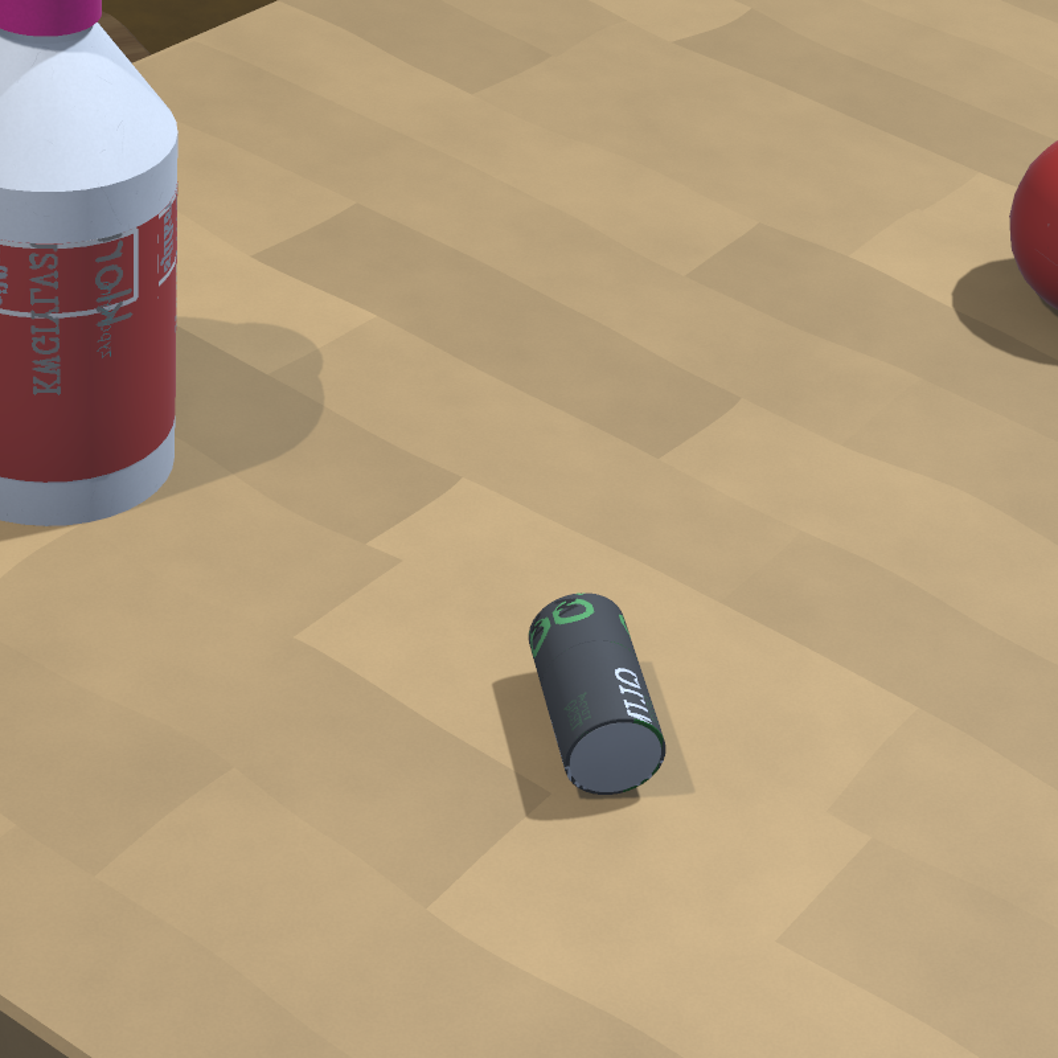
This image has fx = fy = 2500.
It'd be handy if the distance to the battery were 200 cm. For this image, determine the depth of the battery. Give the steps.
True span: about 2.5 cm
Edge pixels: (548, 707), (645, 679)
Apparent span = sqrt((645 - 548)^2 + (707 - 679)^2) = 101 px
Distance = focal length * true span / apparent span = 2500 * 2.5 / 101 = 61.9 cm
